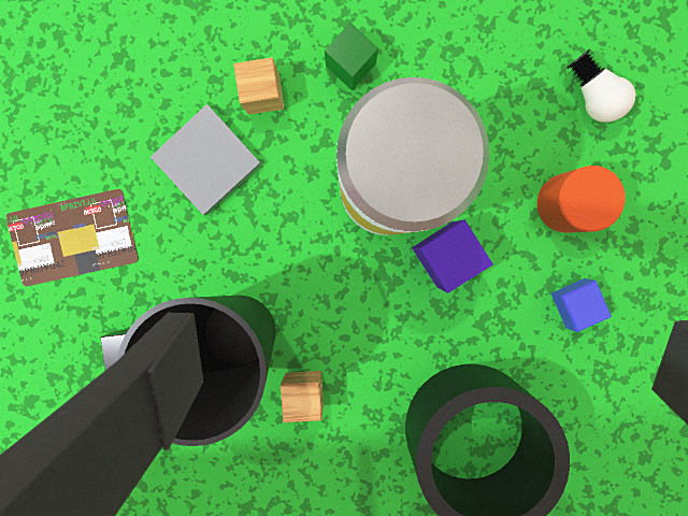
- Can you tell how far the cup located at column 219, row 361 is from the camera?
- 29.6cm
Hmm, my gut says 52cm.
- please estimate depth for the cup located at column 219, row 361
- 29.6cm
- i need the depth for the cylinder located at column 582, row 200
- 26.5cm
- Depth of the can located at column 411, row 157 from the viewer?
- 17.6cm
